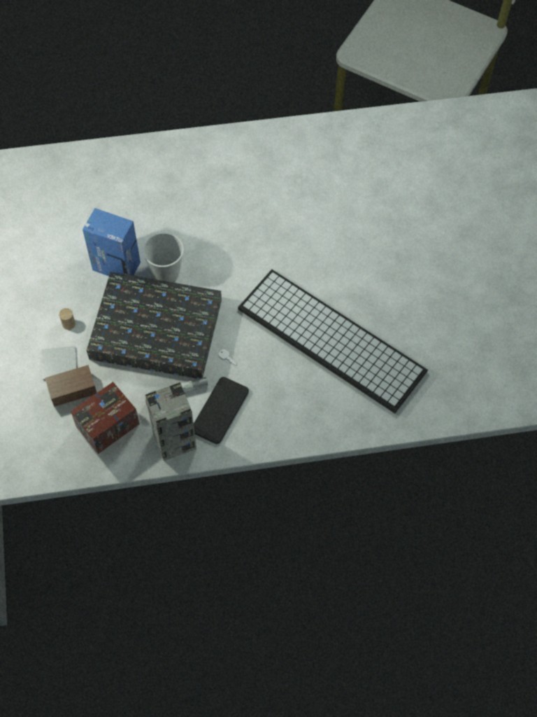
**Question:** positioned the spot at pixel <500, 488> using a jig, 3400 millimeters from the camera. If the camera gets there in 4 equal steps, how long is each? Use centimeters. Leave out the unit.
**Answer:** 85

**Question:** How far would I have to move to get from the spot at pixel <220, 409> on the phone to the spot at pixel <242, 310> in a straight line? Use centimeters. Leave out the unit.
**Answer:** 26

